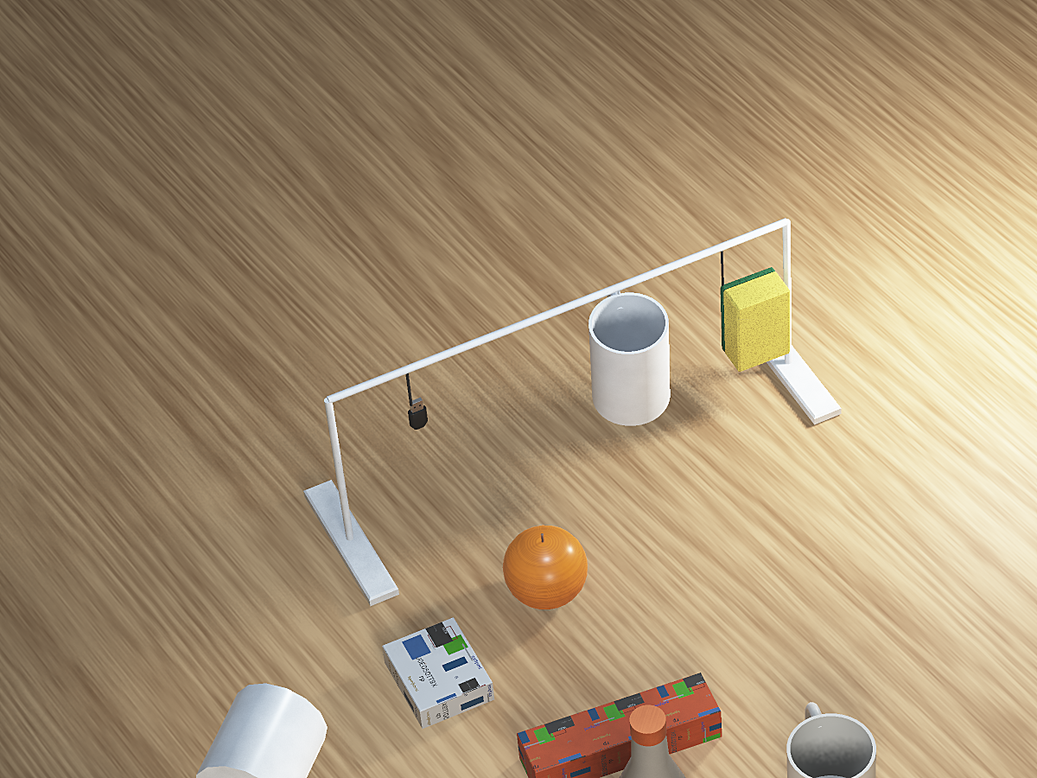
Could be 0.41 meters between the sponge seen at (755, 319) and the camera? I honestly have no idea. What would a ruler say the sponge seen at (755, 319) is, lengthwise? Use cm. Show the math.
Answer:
Distance ~ 320.0 cm
Endpoints: (755, 273), (755, 365)
Span in the image = 365 - 273 = 92 px
Focal length ~ 3310 px
Actual span = distance * span in the image / focal length = 320.0 * 92 / 3310 = 8.9 cm
